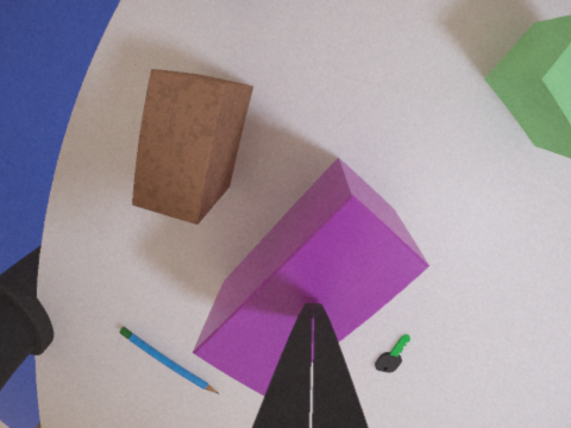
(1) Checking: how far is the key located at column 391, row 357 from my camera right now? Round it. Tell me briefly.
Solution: Maybe 9 inches.
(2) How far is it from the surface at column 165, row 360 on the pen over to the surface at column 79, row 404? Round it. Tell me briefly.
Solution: 8 inches or so.
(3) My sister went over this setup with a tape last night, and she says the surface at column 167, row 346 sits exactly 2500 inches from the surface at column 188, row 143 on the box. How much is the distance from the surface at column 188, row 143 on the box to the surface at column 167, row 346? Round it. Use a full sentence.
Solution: Roughly 8 inches. The 2500 inches figure must have the wrong number or unit.
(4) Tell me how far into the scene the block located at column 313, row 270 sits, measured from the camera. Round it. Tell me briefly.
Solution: I'd estimate 5 inches.
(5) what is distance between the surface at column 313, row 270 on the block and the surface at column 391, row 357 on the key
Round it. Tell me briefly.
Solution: Around 6 inches, point to point.
